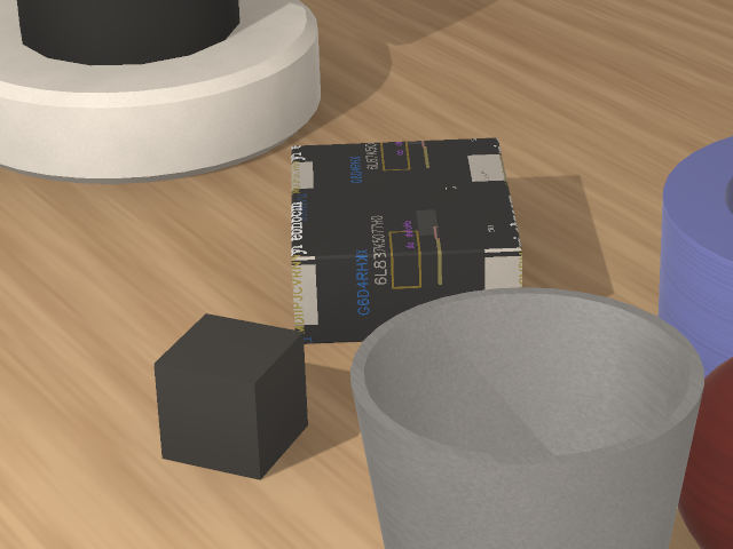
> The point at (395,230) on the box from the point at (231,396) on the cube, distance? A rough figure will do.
4 inches
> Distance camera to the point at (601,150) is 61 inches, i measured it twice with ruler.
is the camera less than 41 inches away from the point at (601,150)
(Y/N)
N
